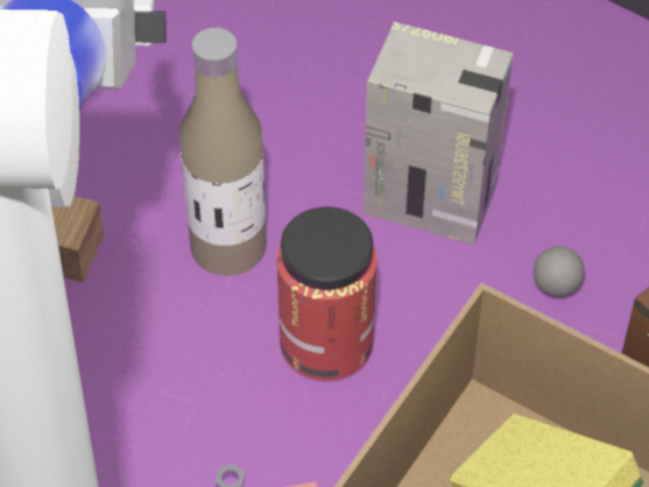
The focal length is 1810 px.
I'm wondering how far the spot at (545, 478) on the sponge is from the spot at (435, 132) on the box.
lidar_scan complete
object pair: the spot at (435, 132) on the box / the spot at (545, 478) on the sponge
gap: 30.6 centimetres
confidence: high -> 30.6 centimetres
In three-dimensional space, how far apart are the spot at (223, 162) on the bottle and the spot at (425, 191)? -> about 19.2 centimetres
